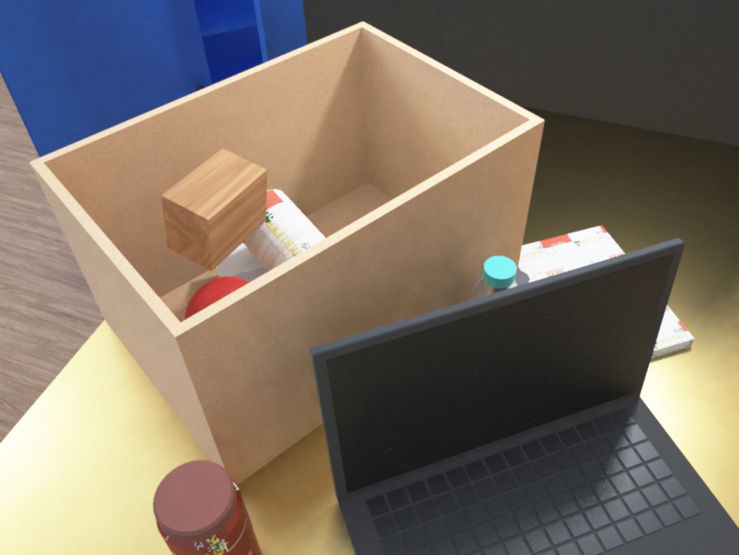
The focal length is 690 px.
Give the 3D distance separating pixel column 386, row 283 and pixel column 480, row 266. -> 0.142 m.
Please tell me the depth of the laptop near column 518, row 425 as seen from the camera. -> 0.626 m.
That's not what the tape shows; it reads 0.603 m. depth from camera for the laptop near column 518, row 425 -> 0.603 m.
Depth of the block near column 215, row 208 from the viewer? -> 0.574 m.
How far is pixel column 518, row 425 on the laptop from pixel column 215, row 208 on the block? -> 0.319 m.
